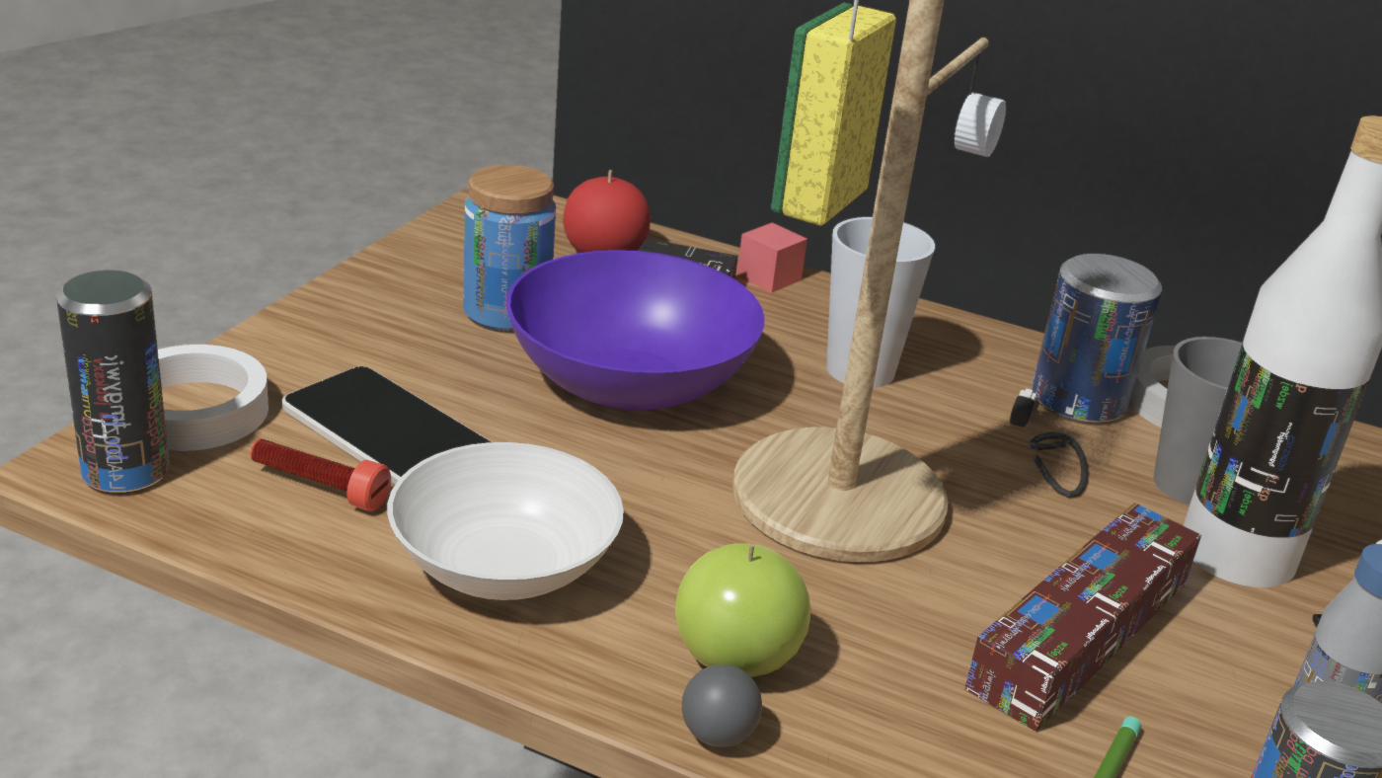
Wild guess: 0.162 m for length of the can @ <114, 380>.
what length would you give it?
0.14 m
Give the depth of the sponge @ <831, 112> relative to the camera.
0.747 m
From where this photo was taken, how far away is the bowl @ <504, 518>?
0.934 m
